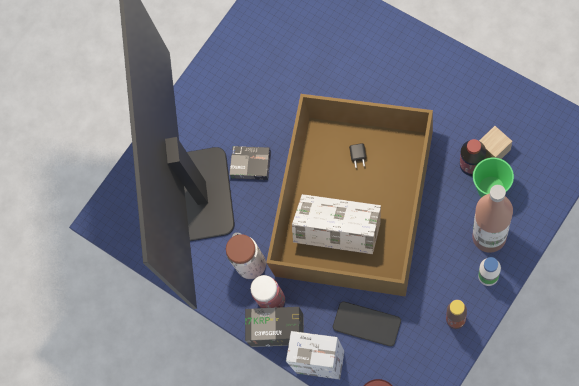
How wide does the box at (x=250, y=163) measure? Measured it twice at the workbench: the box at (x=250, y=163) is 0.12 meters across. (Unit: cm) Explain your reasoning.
Actual span ≈ 12.0 cm, as given
There's nothing to calculate: the width is 12.0 cm.
